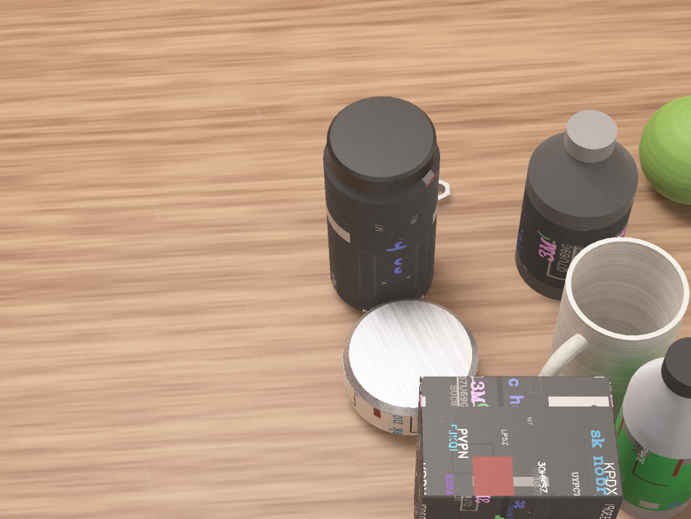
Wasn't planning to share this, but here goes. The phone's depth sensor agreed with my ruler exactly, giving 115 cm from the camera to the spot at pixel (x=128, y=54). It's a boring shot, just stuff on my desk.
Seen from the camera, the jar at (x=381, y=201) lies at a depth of 87 cm.
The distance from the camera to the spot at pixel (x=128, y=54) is 115 cm.
